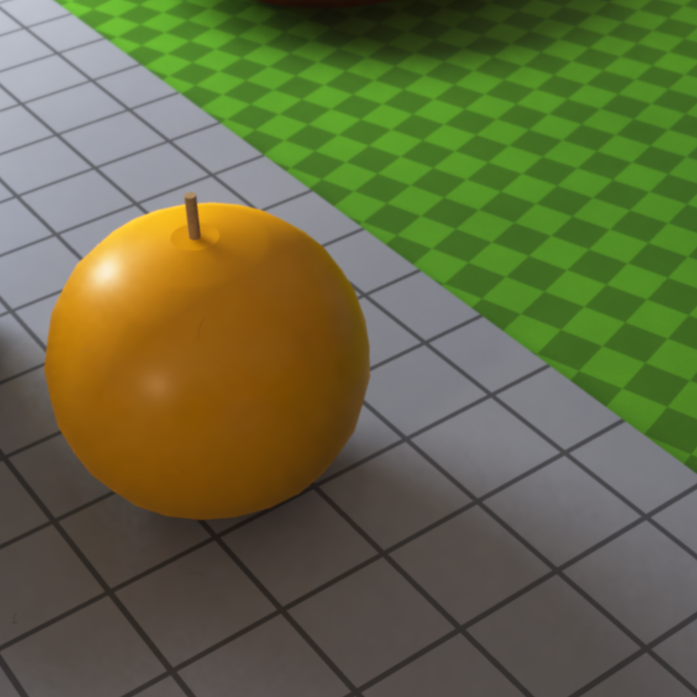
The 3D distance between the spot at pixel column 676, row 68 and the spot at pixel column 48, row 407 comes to 0.26 metres.
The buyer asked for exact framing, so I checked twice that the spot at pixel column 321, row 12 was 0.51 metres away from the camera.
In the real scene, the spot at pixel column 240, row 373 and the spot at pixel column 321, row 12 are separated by 0.274 metres, point to point.
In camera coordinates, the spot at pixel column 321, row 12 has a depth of 0.51 metres.
